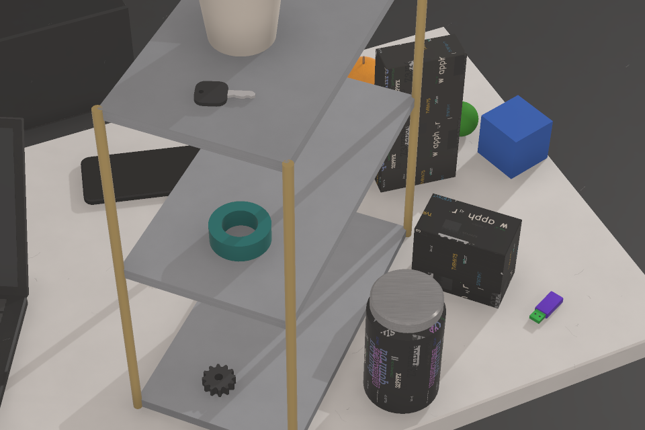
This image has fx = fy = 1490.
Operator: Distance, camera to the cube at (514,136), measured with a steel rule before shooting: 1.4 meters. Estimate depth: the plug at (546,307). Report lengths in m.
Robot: 1.31
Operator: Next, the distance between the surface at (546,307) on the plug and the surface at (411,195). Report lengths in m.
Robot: 0.16
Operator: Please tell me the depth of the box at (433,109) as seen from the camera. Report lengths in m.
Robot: 1.36
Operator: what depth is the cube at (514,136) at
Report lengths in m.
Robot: 1.4
